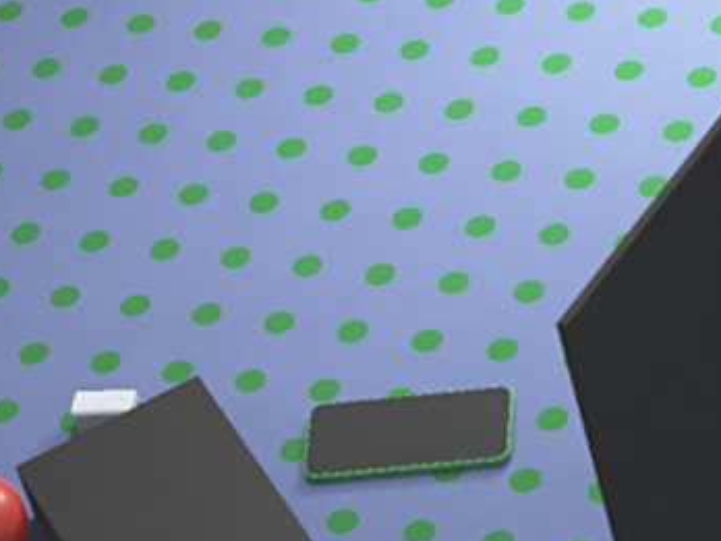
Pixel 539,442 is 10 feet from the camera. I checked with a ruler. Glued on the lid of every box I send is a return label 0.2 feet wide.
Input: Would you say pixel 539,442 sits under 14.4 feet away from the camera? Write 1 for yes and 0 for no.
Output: 1
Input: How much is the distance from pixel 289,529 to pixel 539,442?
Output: 0.6 feet.
